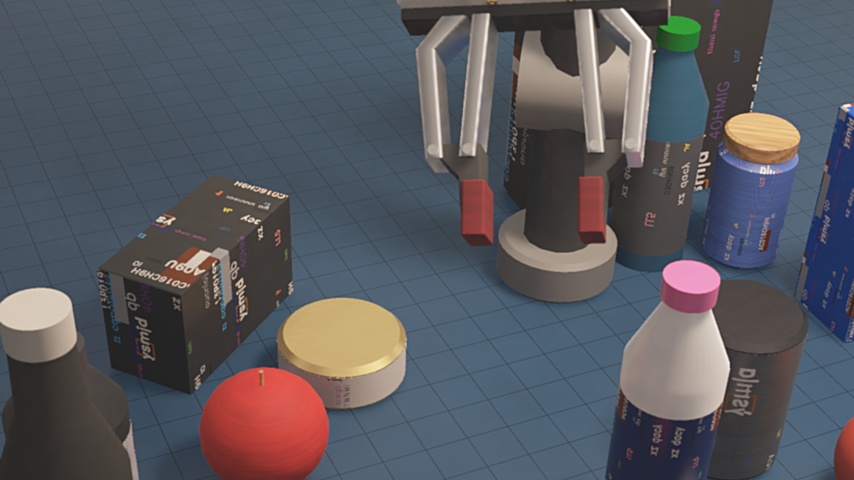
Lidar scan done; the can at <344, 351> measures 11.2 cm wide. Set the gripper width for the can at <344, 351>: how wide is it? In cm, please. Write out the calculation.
Actual span = 11.2 cm (as stated)
No estimate is needed, so the answer is 11.2 cm.
